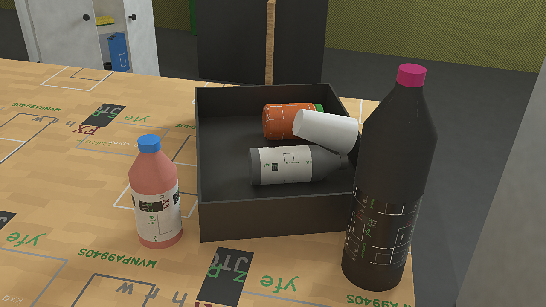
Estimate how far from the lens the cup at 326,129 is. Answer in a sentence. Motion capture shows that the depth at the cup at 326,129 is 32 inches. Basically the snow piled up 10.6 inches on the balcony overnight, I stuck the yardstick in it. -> The answer is 32 inches.
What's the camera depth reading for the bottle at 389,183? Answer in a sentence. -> The camera is 21.3 inches from the bottle at 389,183.
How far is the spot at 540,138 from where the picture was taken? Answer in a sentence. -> It's 38.7 inches away.
